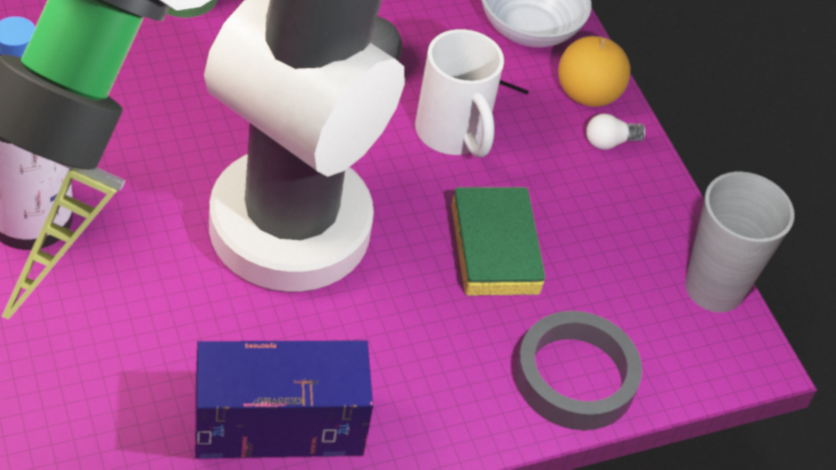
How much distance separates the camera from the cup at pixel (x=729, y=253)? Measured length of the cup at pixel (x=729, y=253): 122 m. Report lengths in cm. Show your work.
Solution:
122 m can't be right, so I'll go by the picture.
Physical size ≈ 12.2 cm
Edge pixels: (690, 296), (767, 179)
Apparent size = √((767 − 690)² + (296 − 179)²) = 140 px
Focal length ≈ 1590 px
Distance from the camera = focal length × physical size / apparent size = 1590 × 12.2 / 140 = 138.6 cm
